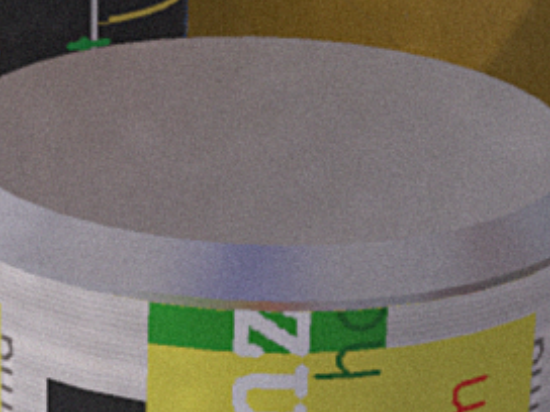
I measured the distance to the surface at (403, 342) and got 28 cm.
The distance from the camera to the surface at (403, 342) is 28 cm.
